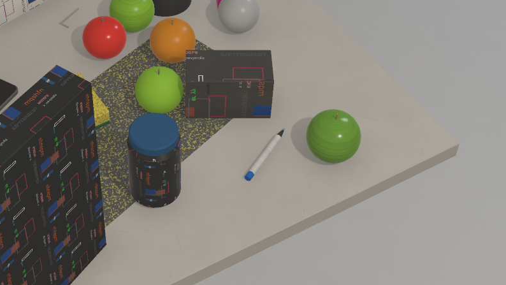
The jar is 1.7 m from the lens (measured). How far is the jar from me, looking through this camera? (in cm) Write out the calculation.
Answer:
Depth = 170.0 cm, as given
No estimate is needed, so the answer is 170.0 cm.
